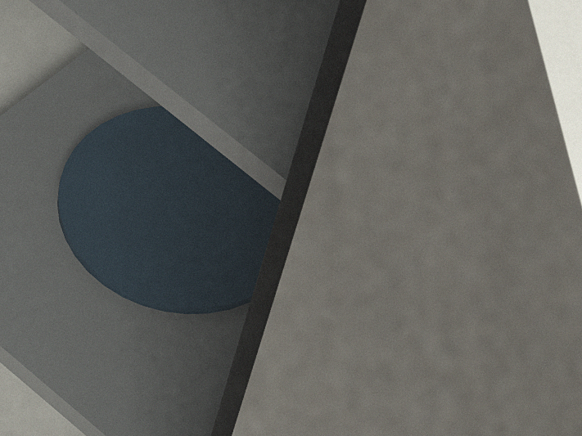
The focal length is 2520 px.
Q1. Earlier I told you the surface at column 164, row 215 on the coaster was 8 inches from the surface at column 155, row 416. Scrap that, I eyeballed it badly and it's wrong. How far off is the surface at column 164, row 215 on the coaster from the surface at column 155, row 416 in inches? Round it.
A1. 4 inches

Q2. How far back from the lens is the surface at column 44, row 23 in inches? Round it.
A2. 43 inches

